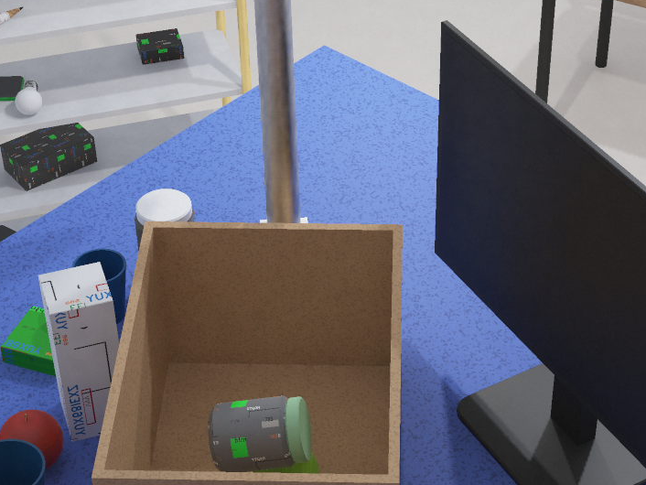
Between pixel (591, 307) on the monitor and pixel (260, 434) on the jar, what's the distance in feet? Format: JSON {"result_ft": 1.2}
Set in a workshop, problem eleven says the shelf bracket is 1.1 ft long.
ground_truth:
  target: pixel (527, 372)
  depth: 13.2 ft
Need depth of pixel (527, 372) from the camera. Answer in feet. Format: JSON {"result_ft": 13.2}
